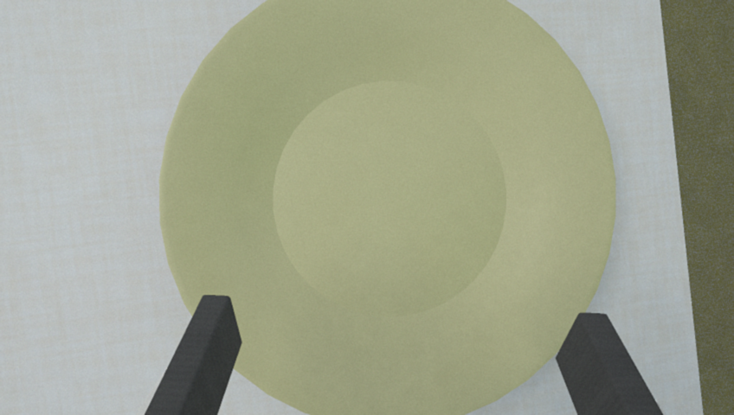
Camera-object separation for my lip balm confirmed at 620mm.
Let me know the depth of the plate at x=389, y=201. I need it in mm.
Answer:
About 197mm from the camera.
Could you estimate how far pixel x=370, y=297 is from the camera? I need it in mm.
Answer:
197mm or so.
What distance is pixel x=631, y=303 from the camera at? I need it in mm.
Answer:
It's roughly 216mm from the lens.
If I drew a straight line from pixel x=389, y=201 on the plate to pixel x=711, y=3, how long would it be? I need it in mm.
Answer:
1378mm or so.
